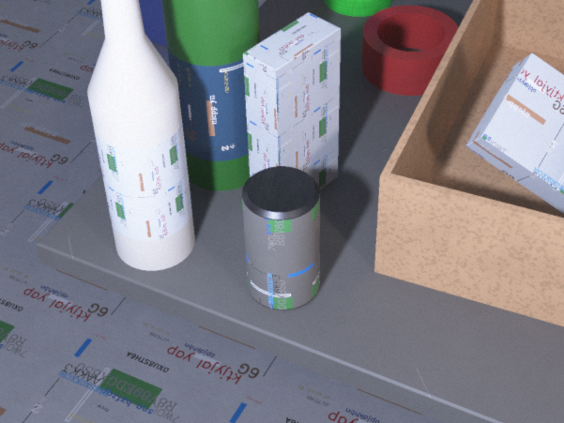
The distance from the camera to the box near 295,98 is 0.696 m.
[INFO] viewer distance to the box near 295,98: 0.696 m.
